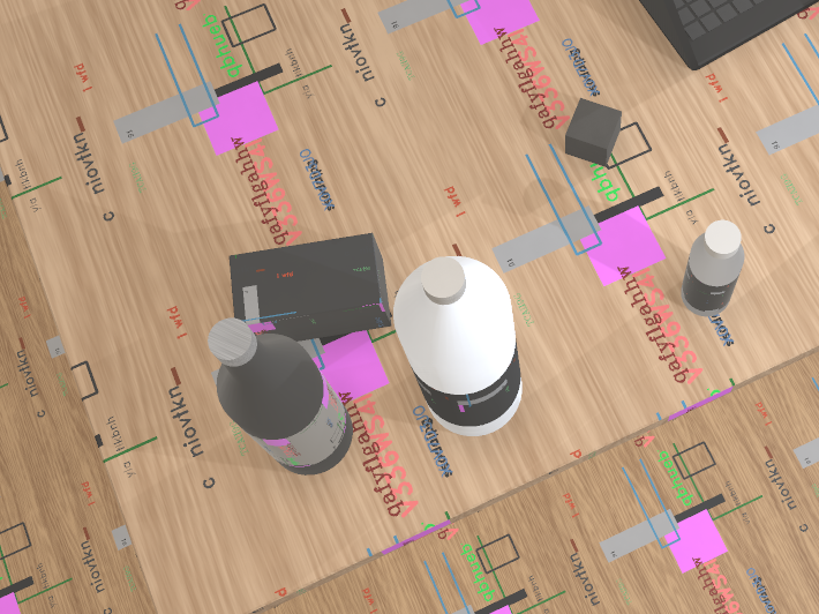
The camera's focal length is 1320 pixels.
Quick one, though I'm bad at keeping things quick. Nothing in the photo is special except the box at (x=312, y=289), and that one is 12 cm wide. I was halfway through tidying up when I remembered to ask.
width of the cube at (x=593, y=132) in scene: 6 cm
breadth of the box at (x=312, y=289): 12 cm
